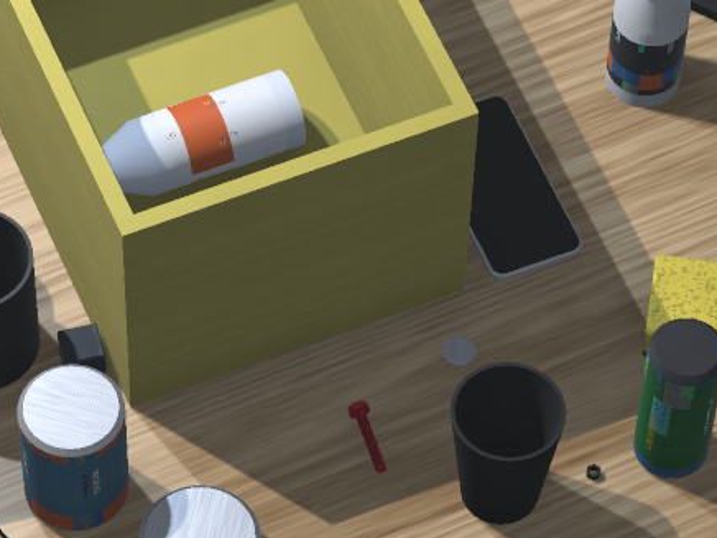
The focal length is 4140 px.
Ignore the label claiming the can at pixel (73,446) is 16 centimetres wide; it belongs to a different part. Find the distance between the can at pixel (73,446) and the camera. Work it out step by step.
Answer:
Real span: about 7.1 cm
Endpoints: (22, 453), (125, 443)
Span in pixels = sqrt((125 - 22)^2 + (453 - 443)^2) = 103 px
Depth = focal length * real span / span in pixels = 4140 * 7.1 / 103 = 285.4 cm
